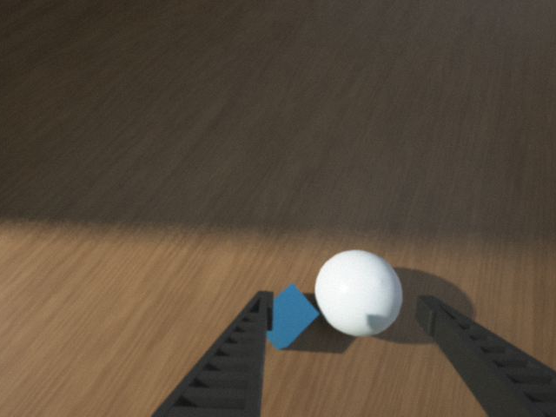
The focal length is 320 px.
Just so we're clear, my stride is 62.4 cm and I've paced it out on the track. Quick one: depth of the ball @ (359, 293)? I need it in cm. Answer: 19.9 centimeters
